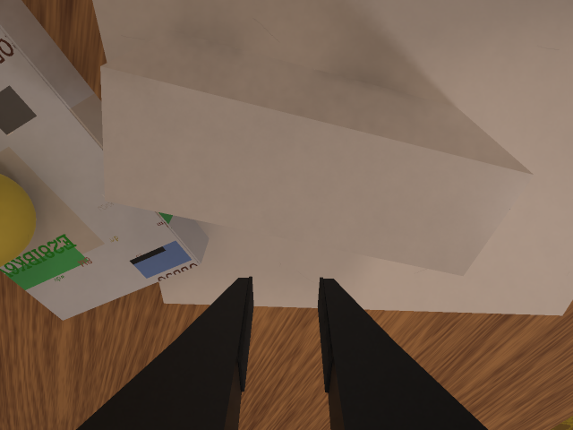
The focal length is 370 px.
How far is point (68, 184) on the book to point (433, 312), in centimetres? 28.9cm
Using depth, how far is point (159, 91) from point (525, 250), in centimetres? 27.3cm
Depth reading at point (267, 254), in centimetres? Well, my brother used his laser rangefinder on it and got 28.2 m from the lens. Roughly 28.2cm. The 28.2 m figure must have the wrong number or unit.
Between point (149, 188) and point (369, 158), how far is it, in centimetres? 9cm
